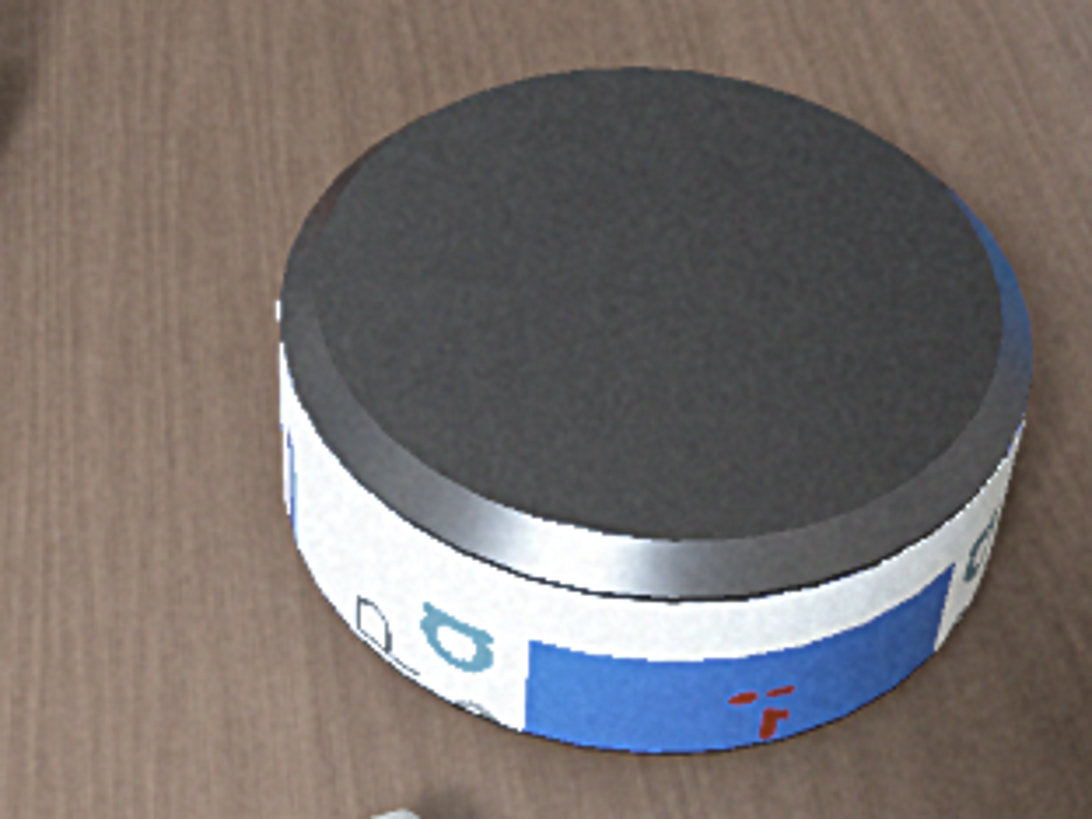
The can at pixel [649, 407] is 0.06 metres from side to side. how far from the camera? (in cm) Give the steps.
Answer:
True size ≈ 6.0 cm (your figure)
Endpoints: (285, 411), (1023, 411)
Size in pixels = 1023 - 285 = 738 px
Focal length ≈ 2540 px
Depth = focal length × true size / size in pixels = 2540 × 6.0 / 738 = 20.7 cm
